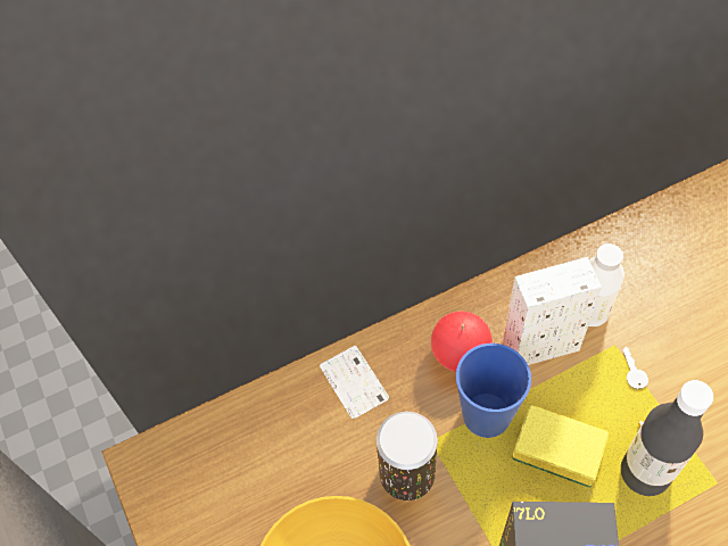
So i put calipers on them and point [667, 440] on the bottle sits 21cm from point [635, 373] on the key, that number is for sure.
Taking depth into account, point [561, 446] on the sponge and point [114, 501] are 109.2cm apart.
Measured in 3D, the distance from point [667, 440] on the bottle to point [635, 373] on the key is 21cm.
